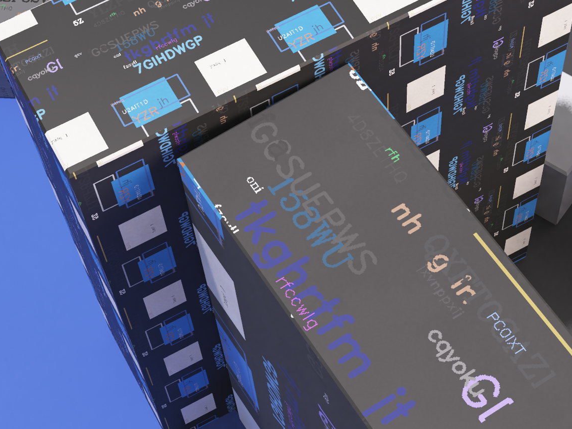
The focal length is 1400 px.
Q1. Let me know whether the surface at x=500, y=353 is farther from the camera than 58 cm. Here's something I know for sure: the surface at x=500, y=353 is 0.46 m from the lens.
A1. nope

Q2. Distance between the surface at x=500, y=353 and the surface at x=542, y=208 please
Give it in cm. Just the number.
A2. 32.4

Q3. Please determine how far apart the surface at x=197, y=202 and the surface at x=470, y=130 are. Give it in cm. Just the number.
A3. 15.7

